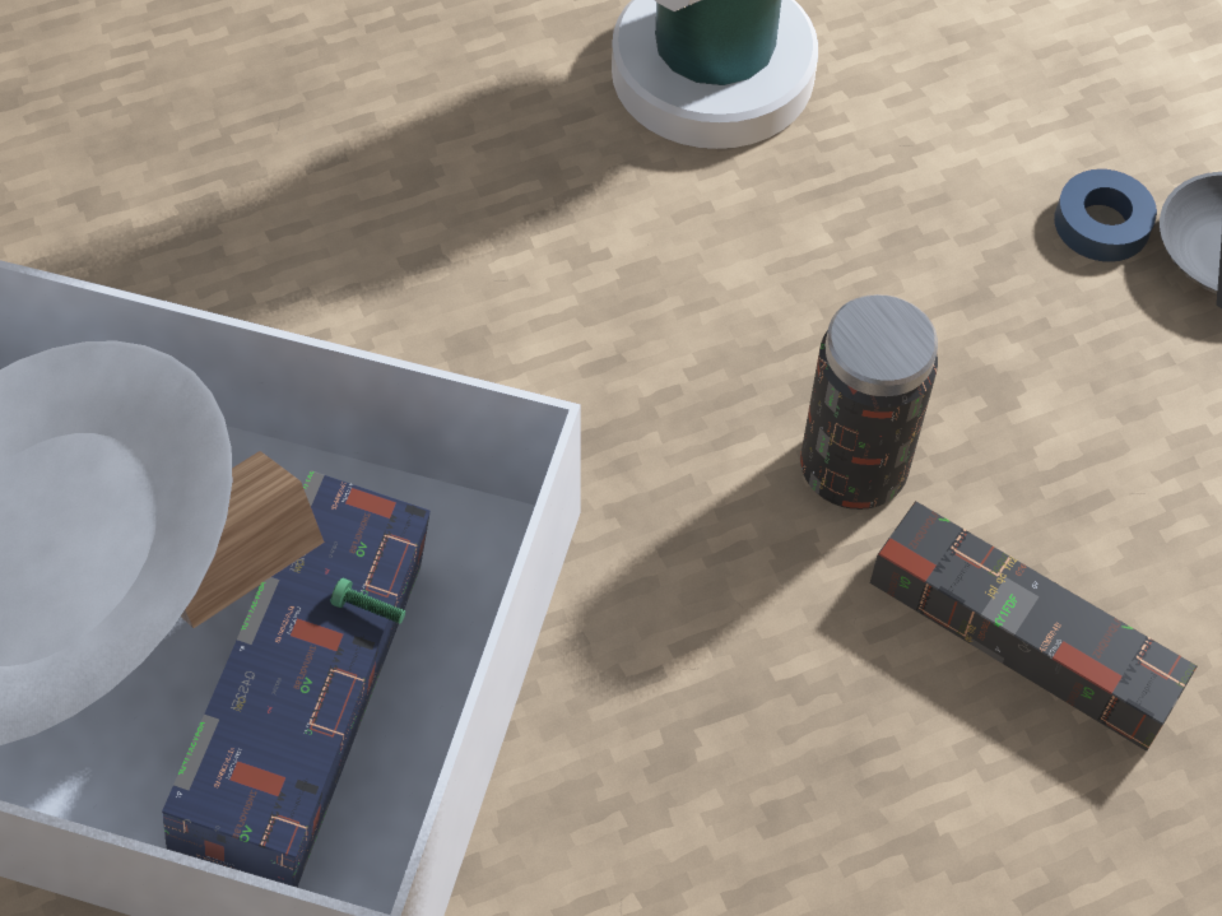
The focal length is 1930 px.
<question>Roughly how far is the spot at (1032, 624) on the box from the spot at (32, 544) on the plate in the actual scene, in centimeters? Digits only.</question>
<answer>54.9</answer>
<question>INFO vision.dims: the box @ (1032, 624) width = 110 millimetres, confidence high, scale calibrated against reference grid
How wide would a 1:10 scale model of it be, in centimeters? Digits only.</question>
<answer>1.1</answer>
